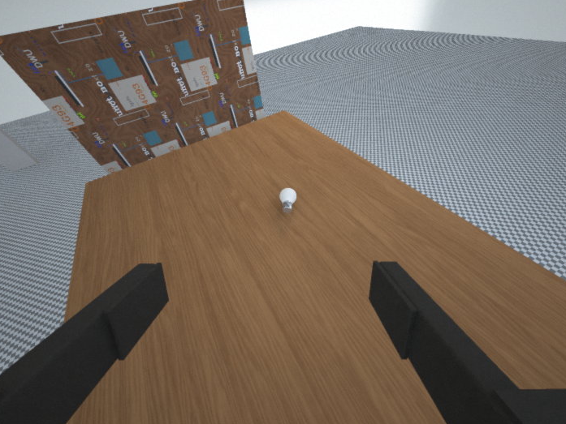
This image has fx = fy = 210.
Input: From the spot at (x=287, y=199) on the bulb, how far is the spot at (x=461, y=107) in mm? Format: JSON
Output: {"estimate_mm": 2358}
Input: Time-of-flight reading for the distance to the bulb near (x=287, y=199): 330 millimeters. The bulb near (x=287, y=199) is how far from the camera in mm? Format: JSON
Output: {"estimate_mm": 330}
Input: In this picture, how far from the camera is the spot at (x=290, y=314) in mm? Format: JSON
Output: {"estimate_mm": 238}
